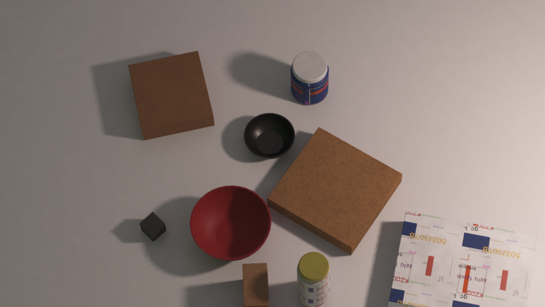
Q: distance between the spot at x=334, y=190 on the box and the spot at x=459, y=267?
31 centimeters
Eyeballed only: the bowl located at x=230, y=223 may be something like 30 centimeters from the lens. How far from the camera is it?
276 centimeters
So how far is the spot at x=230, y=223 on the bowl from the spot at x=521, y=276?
62 centimeters
